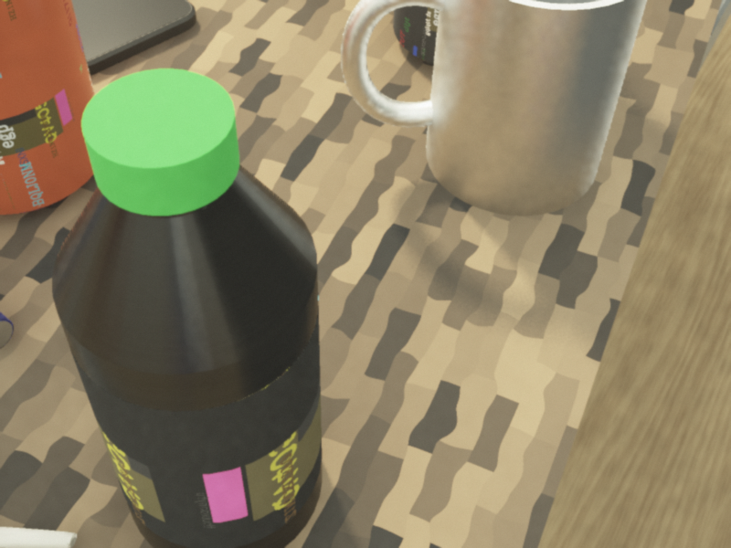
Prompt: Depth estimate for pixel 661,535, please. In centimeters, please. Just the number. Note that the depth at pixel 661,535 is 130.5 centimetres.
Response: 130.5

